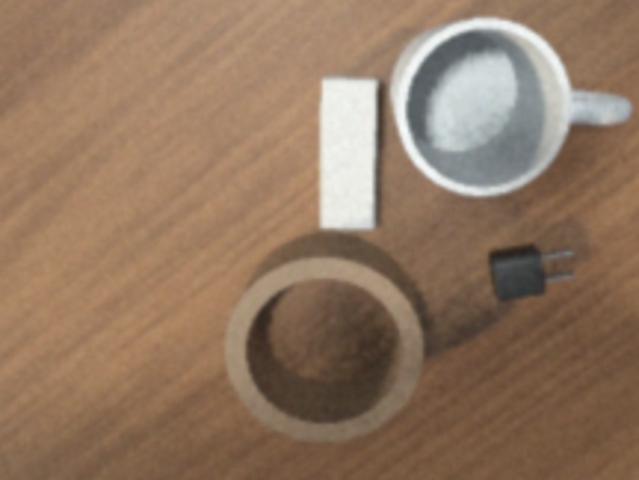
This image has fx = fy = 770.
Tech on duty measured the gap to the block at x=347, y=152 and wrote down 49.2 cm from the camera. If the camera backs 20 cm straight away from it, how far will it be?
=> 69.2 cm
